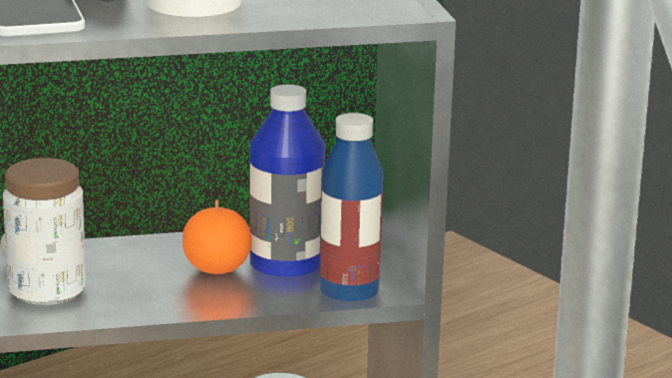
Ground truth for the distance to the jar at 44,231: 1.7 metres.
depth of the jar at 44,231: 1.7 metres
